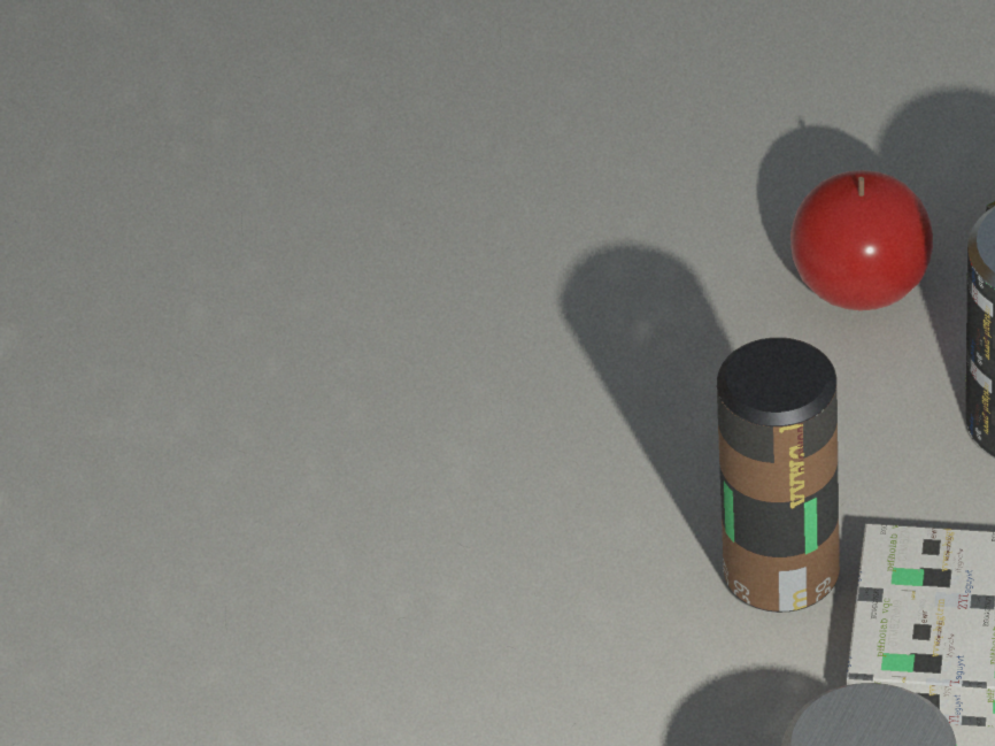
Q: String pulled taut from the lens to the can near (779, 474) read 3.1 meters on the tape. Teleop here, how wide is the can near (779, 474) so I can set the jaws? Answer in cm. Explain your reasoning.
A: Distance from the camera = 310.0 cm (from the question)
Edges: (720, 475), (837, 473)
Span in pixels = √((837 - 720)² + (475 - 473)²) = 117 px
Focal length ≈ 5650 px
True span = distance from the camera × span in pixels / focal length = 310.0 × 117 / 5650 = 6.4 cm
